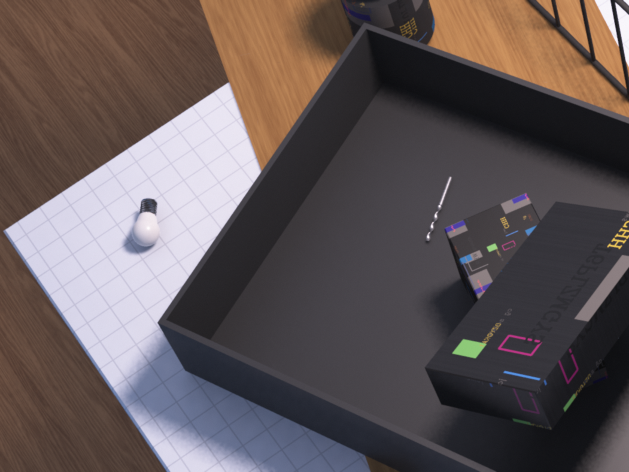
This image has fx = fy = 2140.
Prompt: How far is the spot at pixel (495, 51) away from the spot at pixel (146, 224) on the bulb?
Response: Around 0.32 meters, point to point.

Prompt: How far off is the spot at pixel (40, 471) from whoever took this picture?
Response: 2.43 meters or so.

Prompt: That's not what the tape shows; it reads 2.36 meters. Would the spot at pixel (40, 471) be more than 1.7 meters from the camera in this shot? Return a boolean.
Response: True

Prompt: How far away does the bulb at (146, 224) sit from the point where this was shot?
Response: 1.66 meters.

